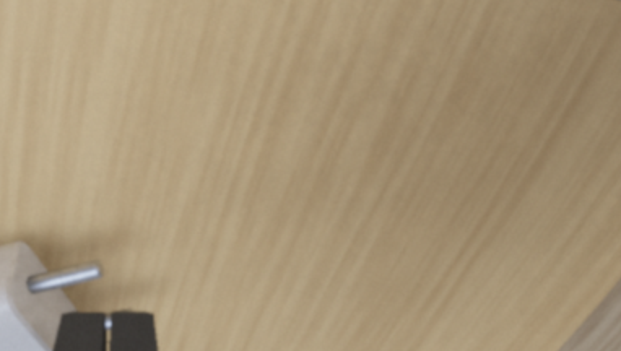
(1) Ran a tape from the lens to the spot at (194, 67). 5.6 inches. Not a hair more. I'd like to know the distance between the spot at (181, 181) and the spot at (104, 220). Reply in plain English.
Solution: The distance from the spot at (181, 181) to the spot at (104, 220) is 0.9 inches.
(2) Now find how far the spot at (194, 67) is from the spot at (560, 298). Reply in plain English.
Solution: A string stretched from the spot at (560, 298) to the spot at (194, 67) would measure 5.6 inches.
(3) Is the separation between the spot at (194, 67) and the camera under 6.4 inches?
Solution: Yep
